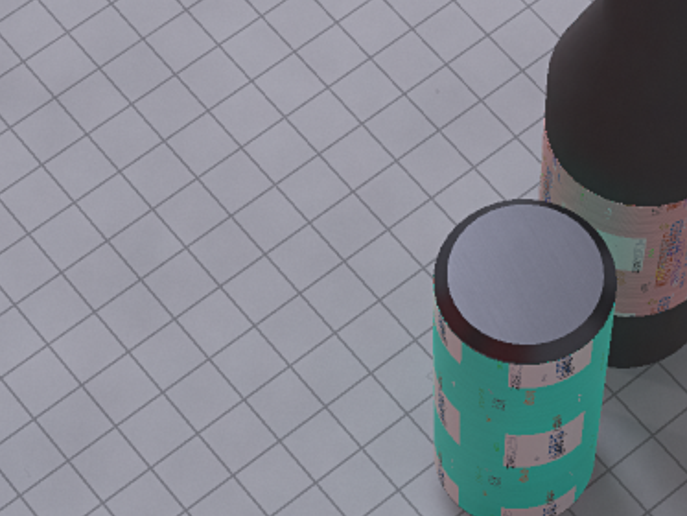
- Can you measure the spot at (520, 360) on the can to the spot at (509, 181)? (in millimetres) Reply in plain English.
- Around 184 millimetres, point to point.
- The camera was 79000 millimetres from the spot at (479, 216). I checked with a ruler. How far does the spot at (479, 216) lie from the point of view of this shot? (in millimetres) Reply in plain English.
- I think there's been a mix-up: it looks like 779 millimetres, not 79000 millimetres.
